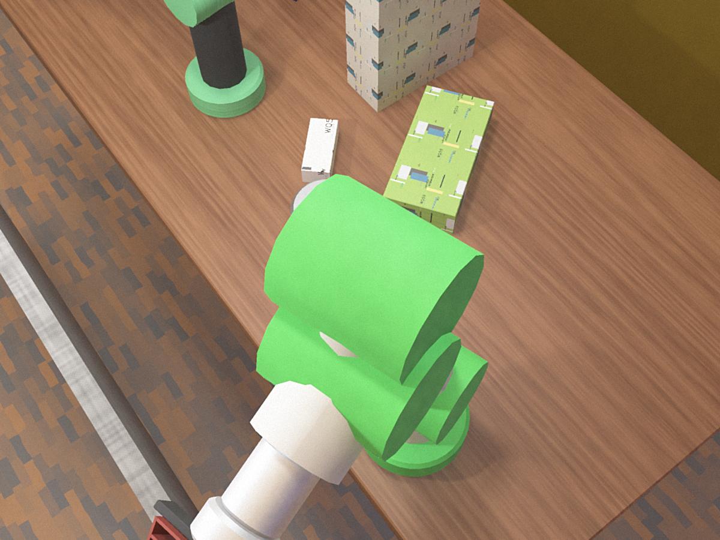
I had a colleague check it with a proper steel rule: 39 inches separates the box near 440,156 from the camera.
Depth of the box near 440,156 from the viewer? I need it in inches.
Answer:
39 inches.
